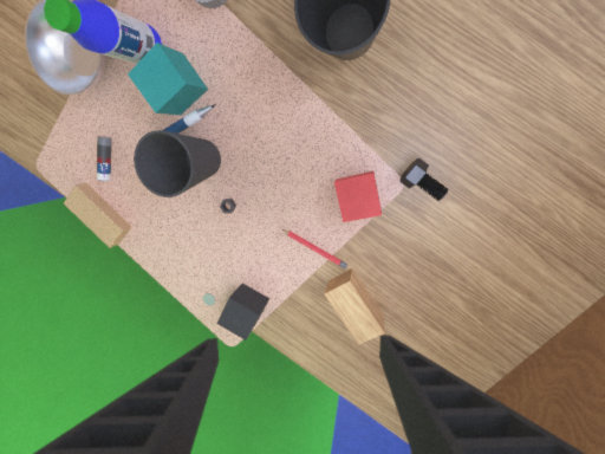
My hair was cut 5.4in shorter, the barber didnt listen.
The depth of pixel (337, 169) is 17.2in.
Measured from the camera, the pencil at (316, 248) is 18.3in away.
